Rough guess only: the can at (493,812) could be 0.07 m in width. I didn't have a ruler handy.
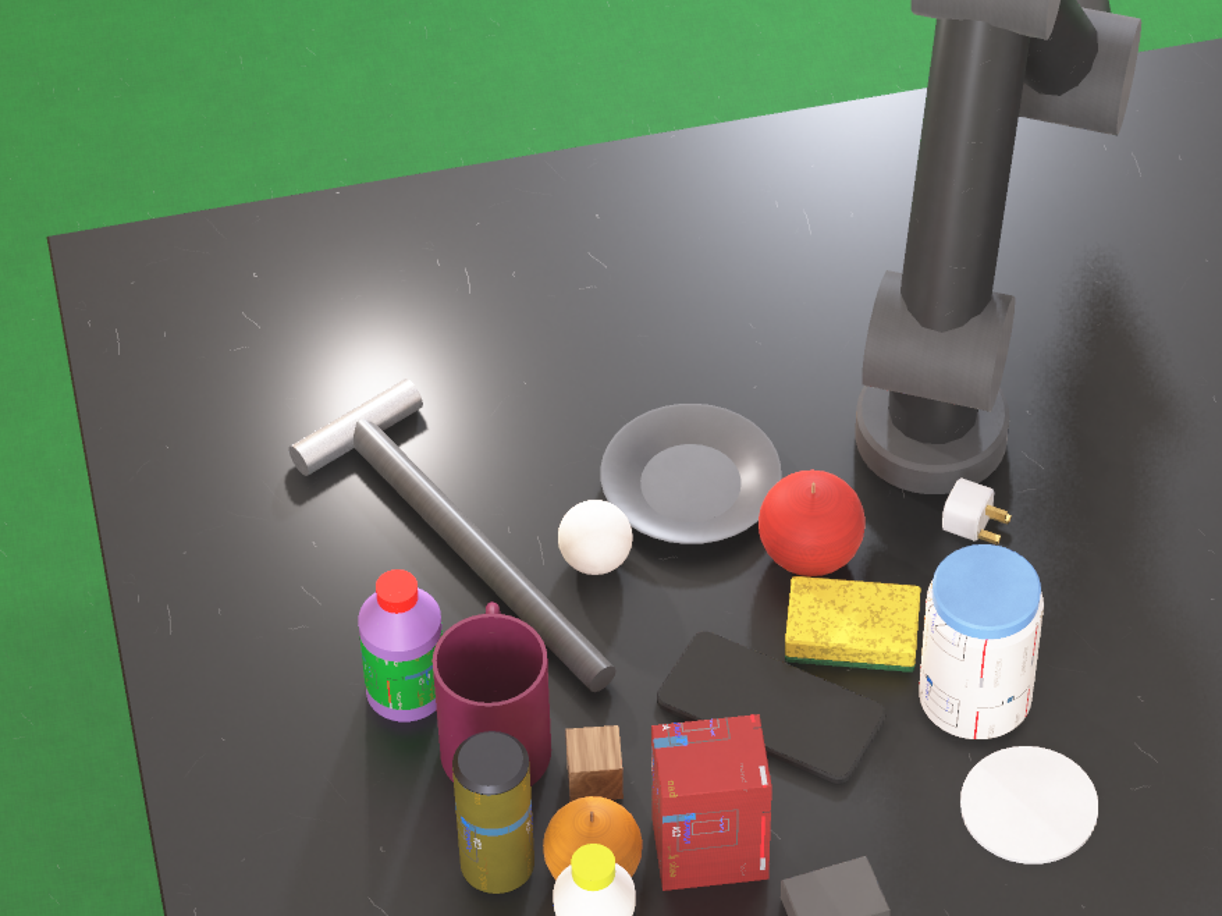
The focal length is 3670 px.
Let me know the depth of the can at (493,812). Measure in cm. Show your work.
Physical span ~ 5.2 cm
Endpoints: (456, 814), (531, 810)
Span in pixels = sqrt((531 - 456)**2 + (814 - 810)**2) = 75 px
Distance = focal length * physical span / span in pixels = 3670 * 5.2 / 75 = 254.5 cm
